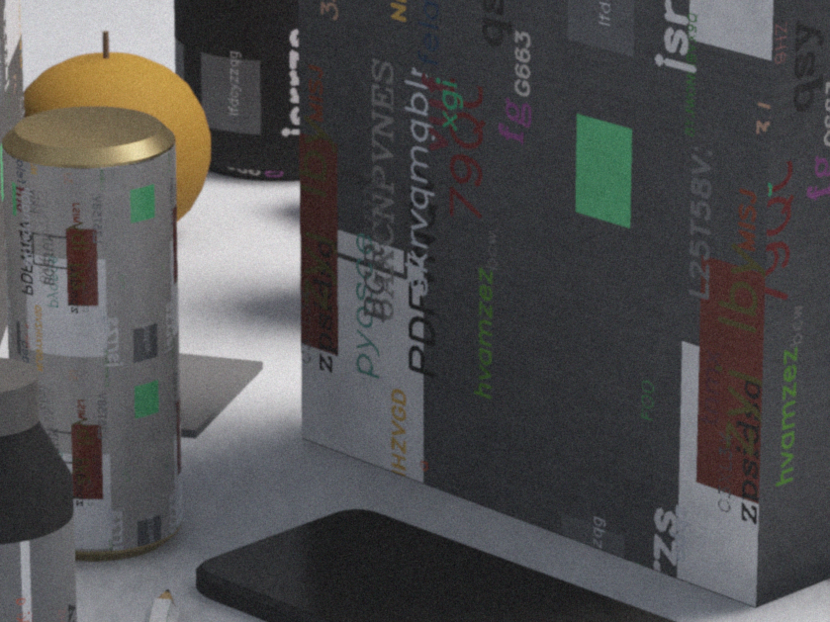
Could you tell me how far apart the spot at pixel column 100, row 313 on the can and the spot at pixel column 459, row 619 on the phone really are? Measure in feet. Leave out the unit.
0.5

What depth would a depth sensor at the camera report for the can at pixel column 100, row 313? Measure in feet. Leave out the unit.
4.5

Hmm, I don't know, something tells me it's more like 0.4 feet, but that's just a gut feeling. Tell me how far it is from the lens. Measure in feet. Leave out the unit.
4.5

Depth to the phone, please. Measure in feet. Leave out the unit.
4.4

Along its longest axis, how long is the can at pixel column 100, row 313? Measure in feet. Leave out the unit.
0.5

